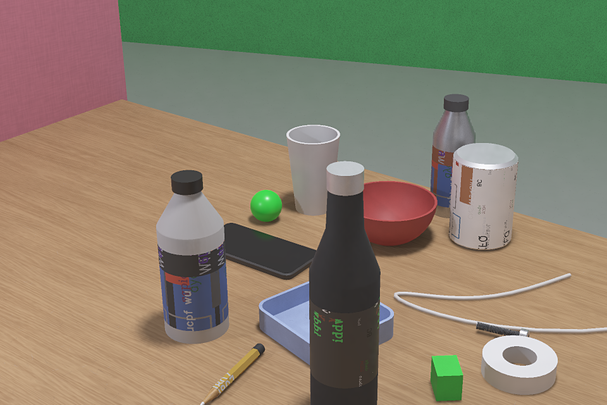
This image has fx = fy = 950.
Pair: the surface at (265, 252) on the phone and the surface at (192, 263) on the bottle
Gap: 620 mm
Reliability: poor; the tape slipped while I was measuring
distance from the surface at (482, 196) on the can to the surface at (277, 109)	3037 mm
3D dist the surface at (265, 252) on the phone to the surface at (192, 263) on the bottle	204 mm
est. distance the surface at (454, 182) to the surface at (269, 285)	247 mm
